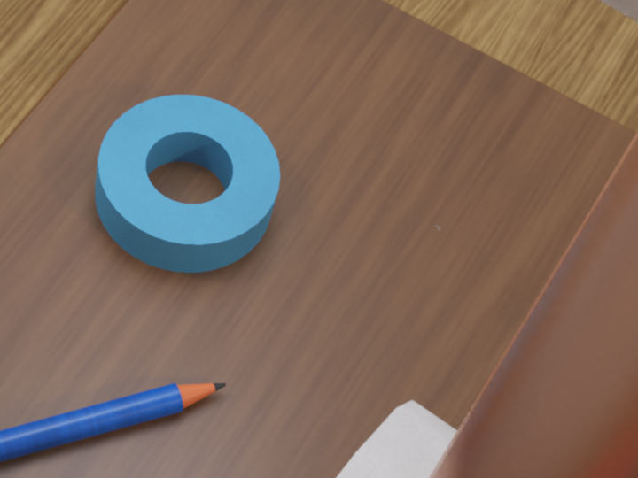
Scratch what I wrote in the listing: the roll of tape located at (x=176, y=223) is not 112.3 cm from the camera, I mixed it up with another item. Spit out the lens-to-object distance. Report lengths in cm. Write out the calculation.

Actual size: about 6.5 cm
Edges: (97, 167), (274, 199)
Size in pixels = sqrt((274 - 97)^2 + (199 - 167)^2) = 180 px
Focal length: about 1690 px
Depth = focal length * actual size / size in pixels = 1690 * 6.5 / 180 = 61.0 cm
